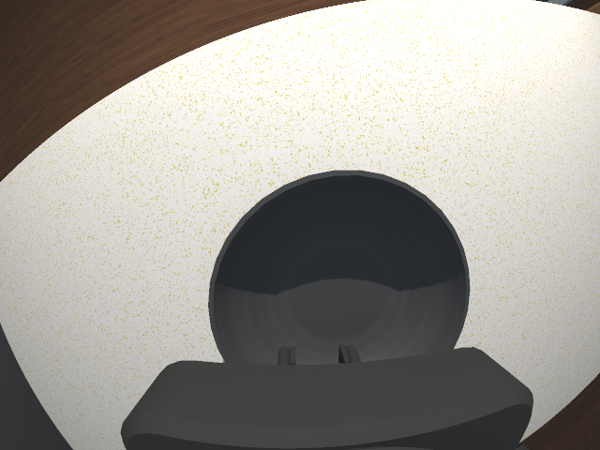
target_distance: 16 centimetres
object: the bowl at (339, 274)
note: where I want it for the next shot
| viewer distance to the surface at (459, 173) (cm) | 19.1 |
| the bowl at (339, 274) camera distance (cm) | 19 |
